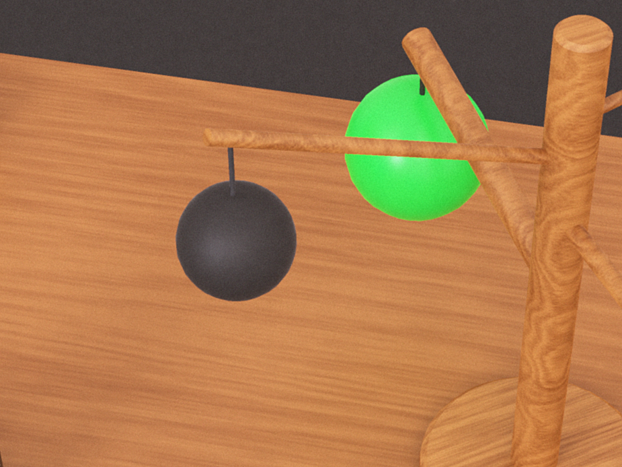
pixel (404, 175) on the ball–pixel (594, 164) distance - 14.1 cm
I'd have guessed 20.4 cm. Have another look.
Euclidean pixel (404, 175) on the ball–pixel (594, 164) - 14.1 cm
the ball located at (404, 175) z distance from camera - 82.4 cm
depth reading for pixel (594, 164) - 69.9 cm
